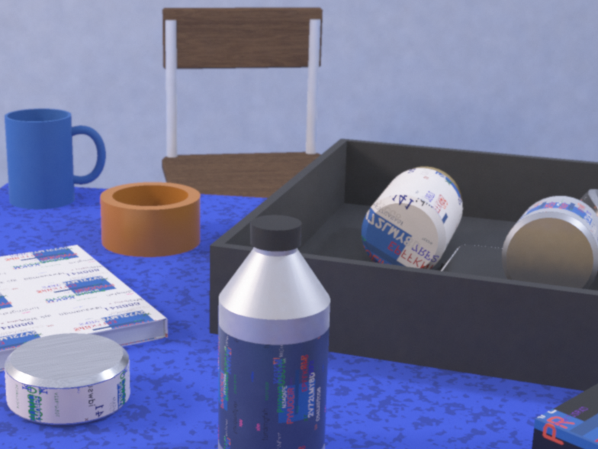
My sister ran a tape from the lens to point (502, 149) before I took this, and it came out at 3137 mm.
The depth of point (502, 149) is 3137 mm.
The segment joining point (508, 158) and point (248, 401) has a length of 467 mm.
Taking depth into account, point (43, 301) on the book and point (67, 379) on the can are 148 mm apart.
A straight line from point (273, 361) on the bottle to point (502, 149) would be 2727 mm long.
